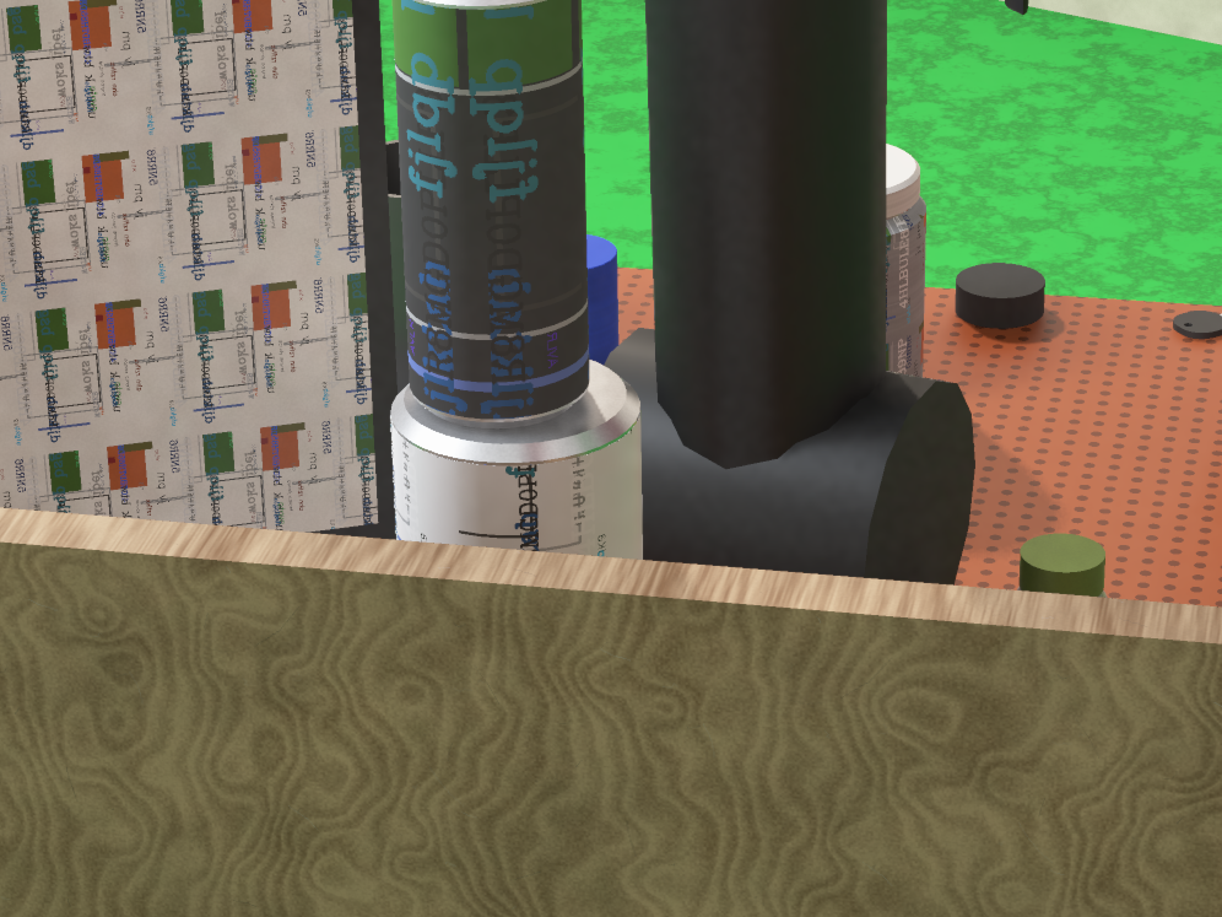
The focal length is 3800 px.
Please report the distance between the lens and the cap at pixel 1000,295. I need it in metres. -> 1.77
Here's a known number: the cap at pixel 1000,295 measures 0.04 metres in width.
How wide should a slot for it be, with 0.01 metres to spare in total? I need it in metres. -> 0.05
